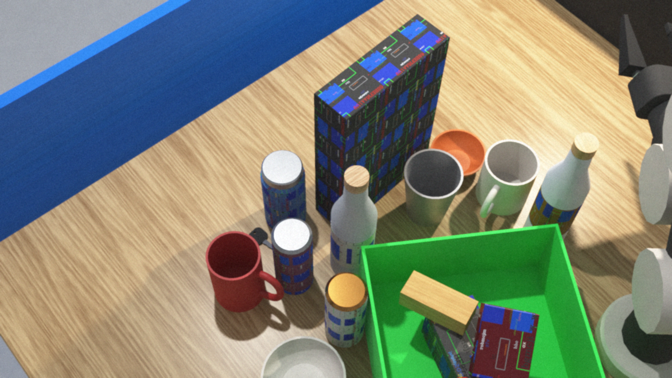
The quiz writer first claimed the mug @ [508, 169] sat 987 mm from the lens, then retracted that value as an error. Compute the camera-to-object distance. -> 1259 mm
